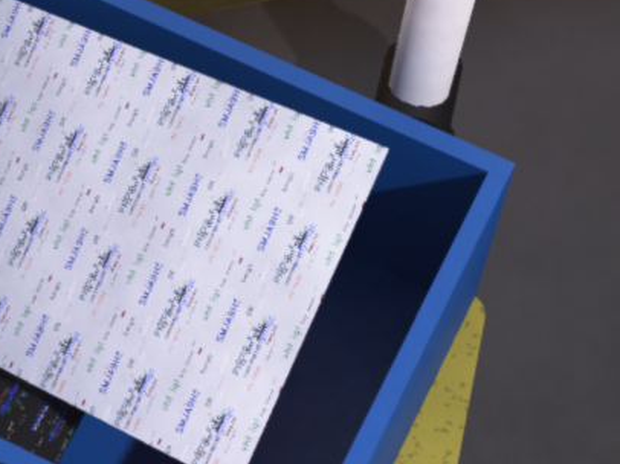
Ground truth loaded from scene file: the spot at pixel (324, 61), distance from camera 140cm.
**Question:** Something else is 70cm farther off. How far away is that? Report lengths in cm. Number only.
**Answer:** 210

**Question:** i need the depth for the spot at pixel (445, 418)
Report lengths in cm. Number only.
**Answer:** 129.1

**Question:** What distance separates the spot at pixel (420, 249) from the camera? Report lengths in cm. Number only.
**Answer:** 126.9

